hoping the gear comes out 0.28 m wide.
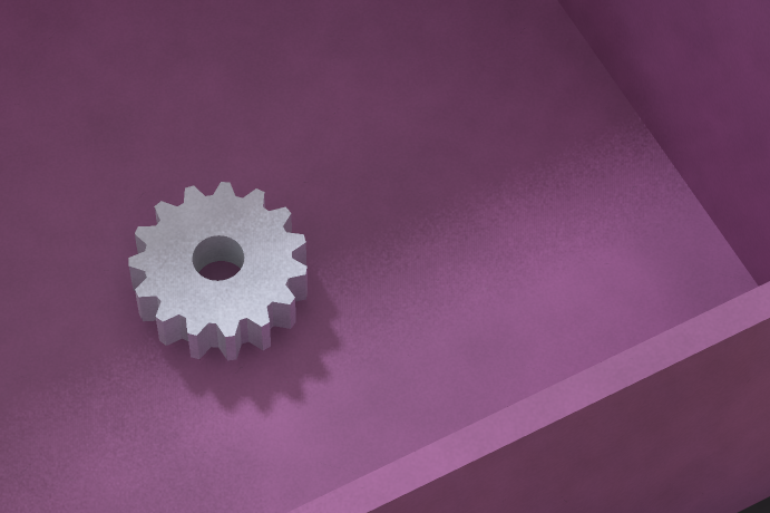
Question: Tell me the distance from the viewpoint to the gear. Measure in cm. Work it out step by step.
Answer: True size ≈ 4.7 cm
Endpoints: (129, 270), (306, 270)
Apparent size = 306 − 129 = 177 px
Focal length ≈ 2050 px
Distance = focal length × true size ÷ apparent size = 2050 × 4.7 ÷ 177 = 54.4 cm
